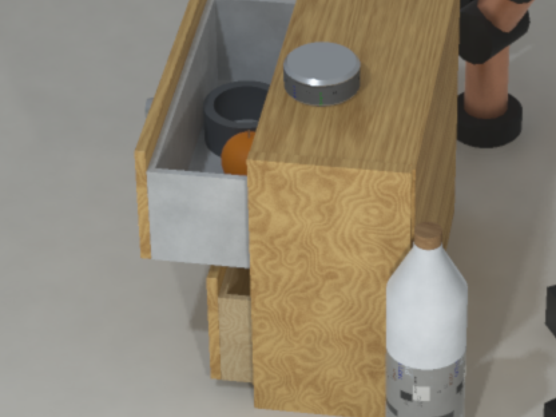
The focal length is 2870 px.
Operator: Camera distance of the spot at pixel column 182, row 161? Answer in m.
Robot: 3.32 m
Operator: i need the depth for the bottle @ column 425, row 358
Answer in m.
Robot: 3.1 m
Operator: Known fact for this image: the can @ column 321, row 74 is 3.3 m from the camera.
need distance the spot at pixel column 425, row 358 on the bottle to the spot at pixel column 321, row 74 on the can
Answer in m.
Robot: 0.35 m
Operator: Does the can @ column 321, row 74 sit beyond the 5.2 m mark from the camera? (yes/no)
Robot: no
